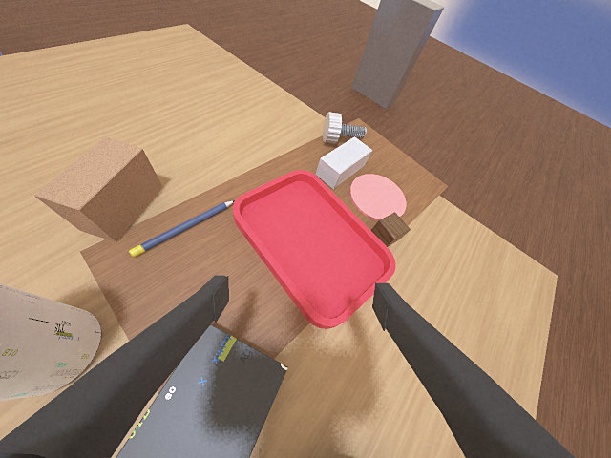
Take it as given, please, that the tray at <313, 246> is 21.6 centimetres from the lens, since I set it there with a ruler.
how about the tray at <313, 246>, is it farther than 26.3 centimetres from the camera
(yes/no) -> No.
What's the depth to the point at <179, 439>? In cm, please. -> 12.5
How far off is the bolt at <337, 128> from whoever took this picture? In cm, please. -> 27.3
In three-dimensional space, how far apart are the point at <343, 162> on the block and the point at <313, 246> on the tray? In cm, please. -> 9.9
